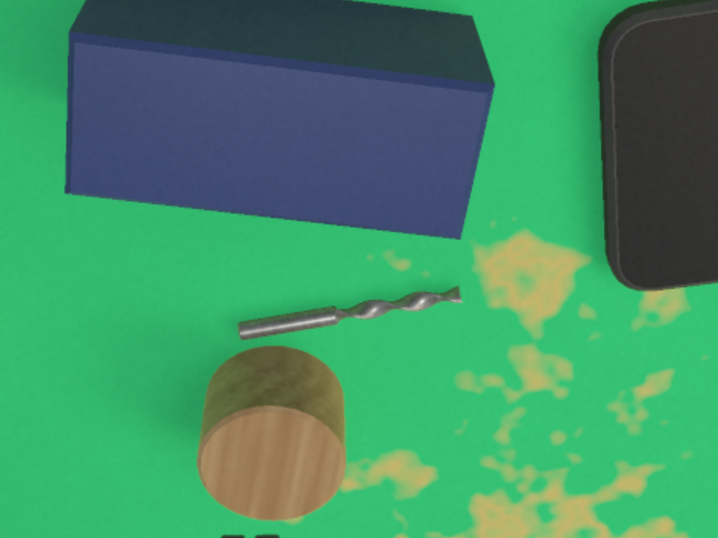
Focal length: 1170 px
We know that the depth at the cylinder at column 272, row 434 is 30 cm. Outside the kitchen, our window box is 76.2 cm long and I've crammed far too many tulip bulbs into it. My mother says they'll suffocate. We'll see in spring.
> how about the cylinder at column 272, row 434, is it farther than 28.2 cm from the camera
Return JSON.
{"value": true}
